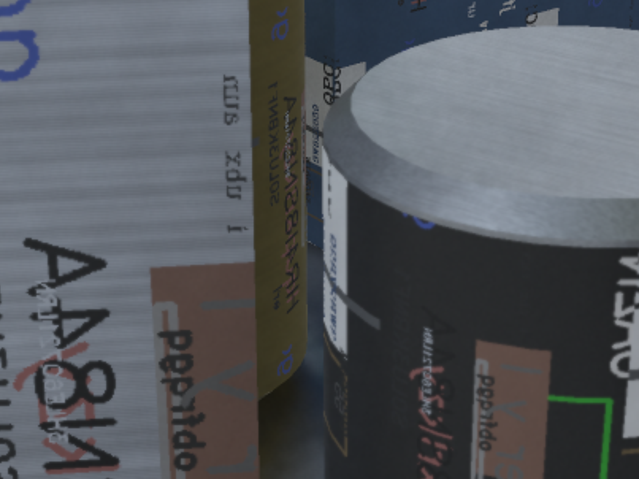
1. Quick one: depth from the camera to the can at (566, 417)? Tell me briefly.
That's 24.9 centimetres.
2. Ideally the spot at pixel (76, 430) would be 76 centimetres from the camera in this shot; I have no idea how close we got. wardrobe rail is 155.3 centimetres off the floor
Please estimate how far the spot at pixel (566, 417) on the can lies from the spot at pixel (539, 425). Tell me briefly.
About 0.4 centimetres.
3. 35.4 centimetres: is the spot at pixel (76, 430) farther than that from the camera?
Nope.
